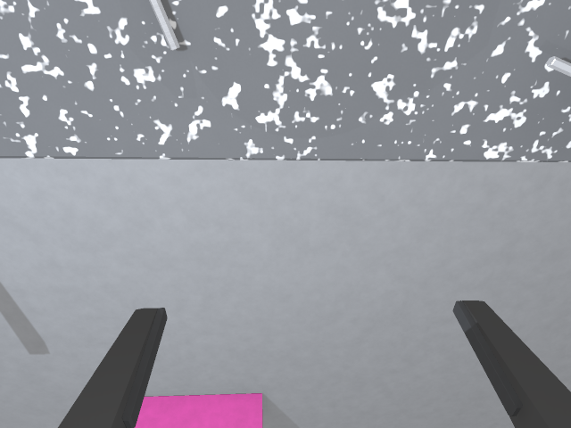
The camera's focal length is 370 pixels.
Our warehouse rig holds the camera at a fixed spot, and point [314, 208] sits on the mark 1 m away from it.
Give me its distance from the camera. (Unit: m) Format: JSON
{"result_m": 1}

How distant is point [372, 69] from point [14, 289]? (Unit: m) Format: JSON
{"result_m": 1.311}

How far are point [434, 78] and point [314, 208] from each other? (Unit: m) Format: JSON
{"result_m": 0.866}

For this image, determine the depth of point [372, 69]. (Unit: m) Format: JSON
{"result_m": 0.133}

